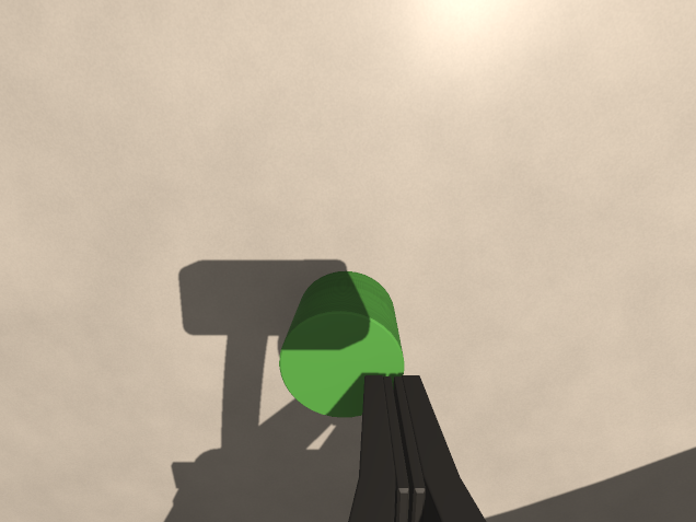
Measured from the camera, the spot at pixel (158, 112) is 10.6cm away.
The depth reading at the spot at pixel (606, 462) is 14.3cm.
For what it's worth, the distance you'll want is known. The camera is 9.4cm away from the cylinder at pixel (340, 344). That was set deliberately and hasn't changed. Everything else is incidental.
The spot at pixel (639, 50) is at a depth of 9.6cm.
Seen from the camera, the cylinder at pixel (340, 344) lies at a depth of 9.4cm.
